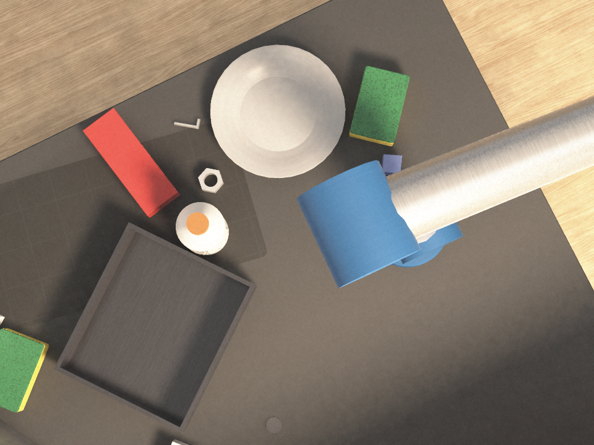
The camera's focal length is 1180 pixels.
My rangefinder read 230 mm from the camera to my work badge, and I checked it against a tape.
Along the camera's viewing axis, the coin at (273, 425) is 1690 mm out.
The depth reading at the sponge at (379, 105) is 1699 mm.
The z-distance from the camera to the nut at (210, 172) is 1708 mm.
